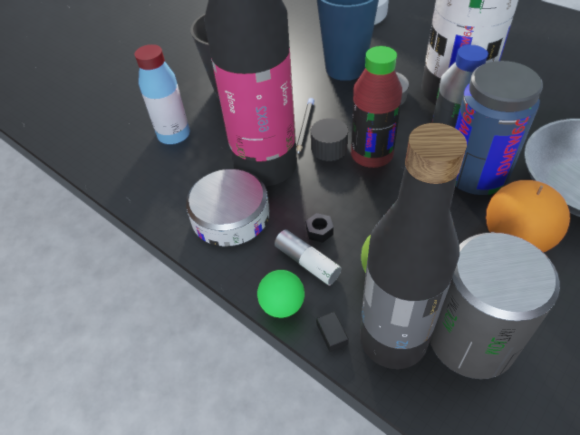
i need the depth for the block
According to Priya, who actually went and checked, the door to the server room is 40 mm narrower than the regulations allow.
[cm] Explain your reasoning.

Actual size ≈ 1.9 cm
Edge pixels: (322, 336), (342, 326)
Apparent size = √((342 − 322)² + (336 − 326)²) = 22 px
Focal length ≈ 500 px
Depth = focal length × actual size ÷ apparent size = 500 × 1.9 ÷ 22 = 43.2 cm
